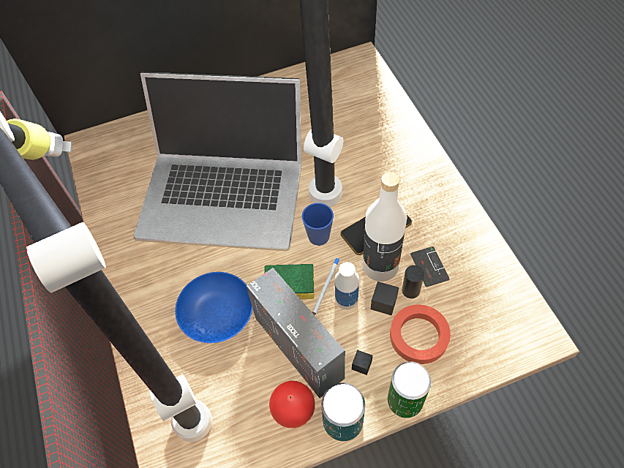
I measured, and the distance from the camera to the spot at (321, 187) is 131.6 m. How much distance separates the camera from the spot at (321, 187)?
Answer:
I think there's been a mix-up: it looks like 131.6 cm, not 131.6 m.
